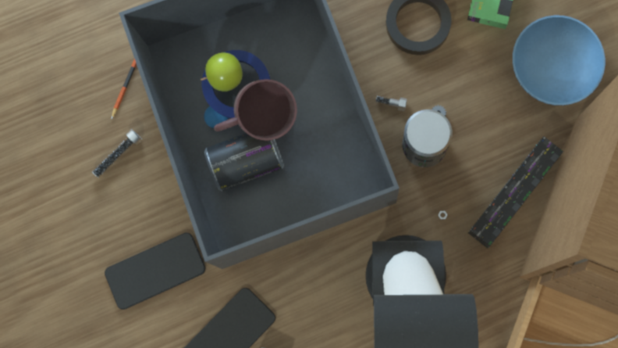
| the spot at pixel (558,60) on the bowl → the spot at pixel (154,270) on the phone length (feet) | 2.4 |
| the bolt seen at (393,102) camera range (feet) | 5.4 |
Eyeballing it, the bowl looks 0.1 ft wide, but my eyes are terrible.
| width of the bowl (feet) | 0.5 |
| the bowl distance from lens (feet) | 5.5 |
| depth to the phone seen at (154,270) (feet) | 5.3 |
